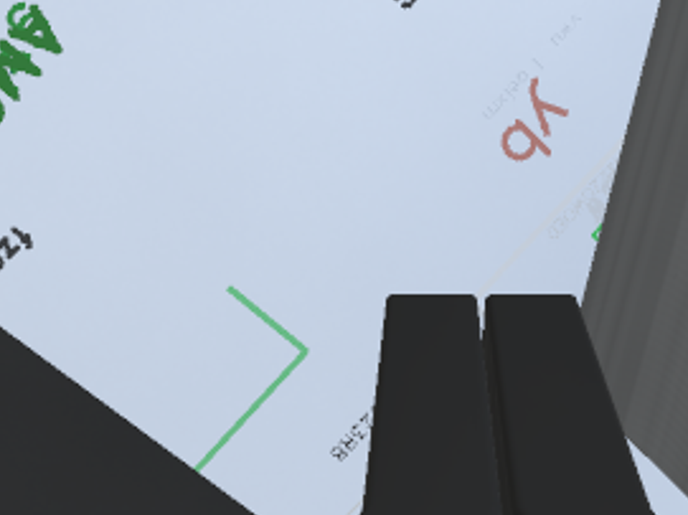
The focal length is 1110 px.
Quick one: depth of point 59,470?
Approx. 16.6 cm
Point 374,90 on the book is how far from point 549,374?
Approx. 4.5 cm
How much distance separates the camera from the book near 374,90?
Approx. 13.2 cm
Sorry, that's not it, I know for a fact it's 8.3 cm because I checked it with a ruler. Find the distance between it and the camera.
8.3 cm
